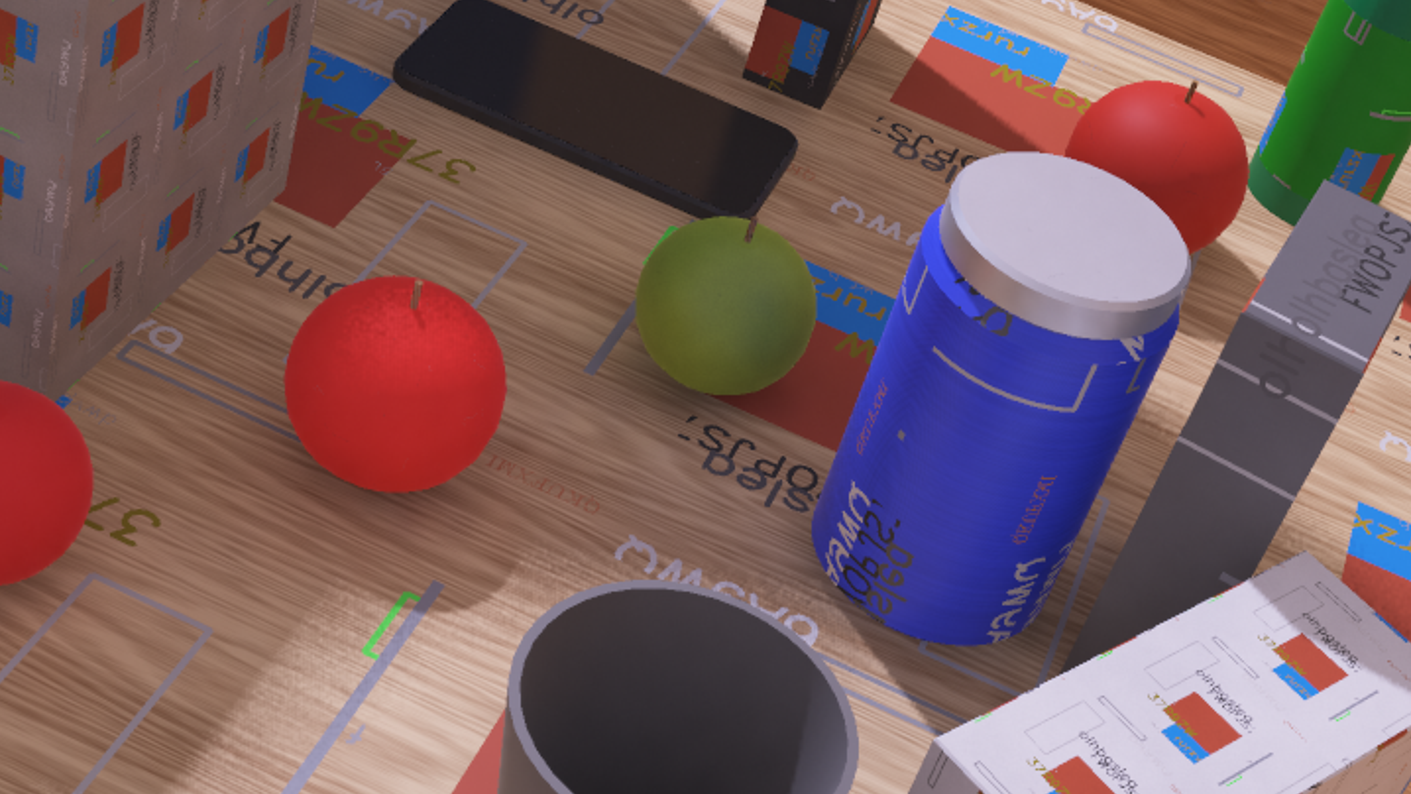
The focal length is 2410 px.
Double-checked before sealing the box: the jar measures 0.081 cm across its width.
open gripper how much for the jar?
I think there's been a mix-up: it looks like 0.081 meters, not 0.081 cm.
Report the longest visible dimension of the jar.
0.164 meters.
